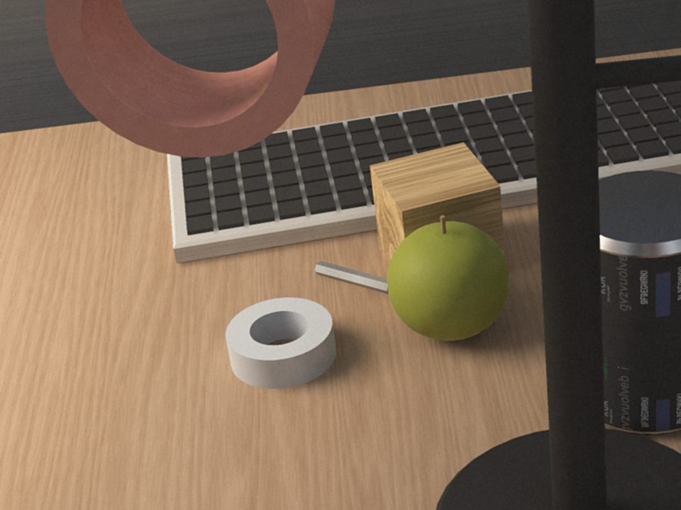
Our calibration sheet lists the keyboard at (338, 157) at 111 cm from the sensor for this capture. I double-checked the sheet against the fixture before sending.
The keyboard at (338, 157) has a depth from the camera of 111 cm.
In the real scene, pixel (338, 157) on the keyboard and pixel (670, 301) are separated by 39 cm, point to point.
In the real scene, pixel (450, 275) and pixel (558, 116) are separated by 28 cm, point to point.
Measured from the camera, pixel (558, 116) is 62 cm away.
